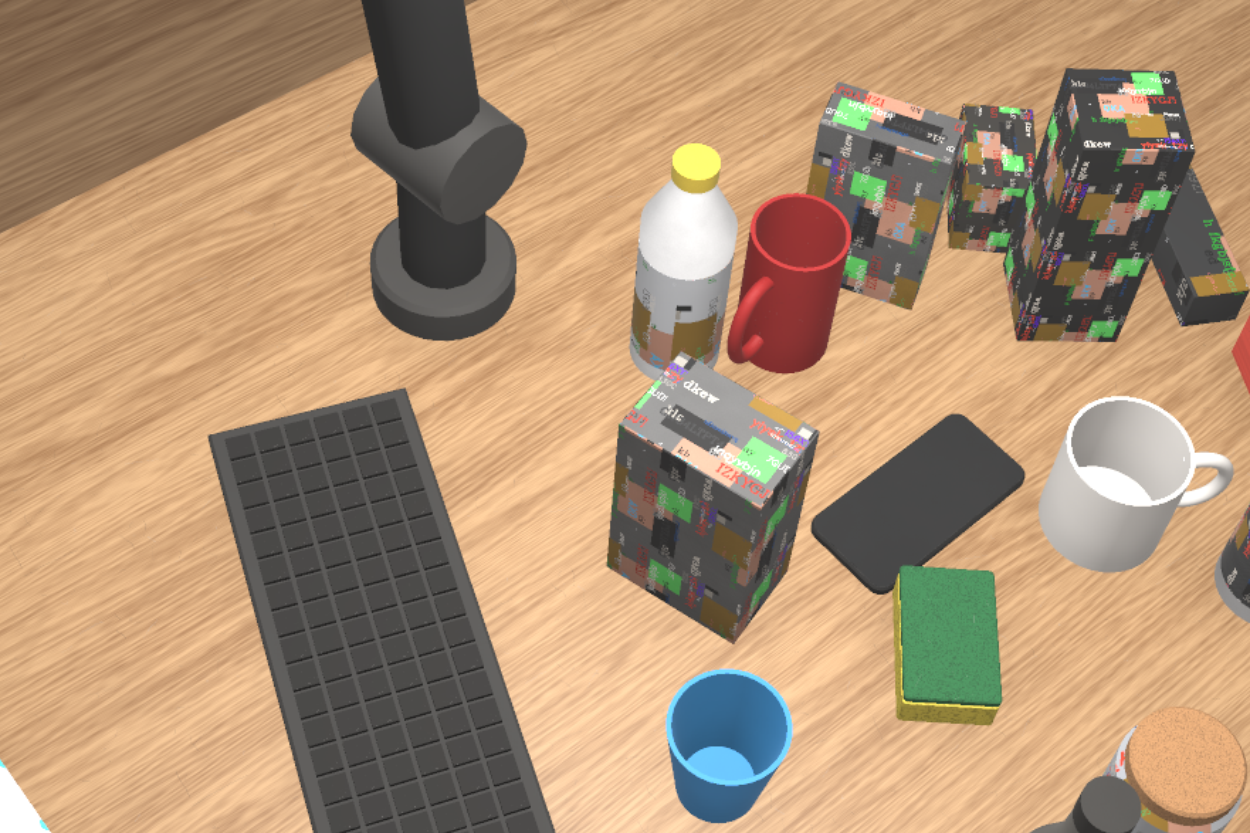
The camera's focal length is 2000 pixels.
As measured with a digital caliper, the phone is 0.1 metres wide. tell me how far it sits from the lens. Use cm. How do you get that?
Physical size = 10.0 cm (from the question)
Opposite edges: (886, 462), (950, 542)
Size in the image = sqrt((950 - 886)^2 + (542 - 462)^2) = 102 px
Depth = focal length * physical size / size in the image = 2000 * 10.0 / 102 = 196.1 cm
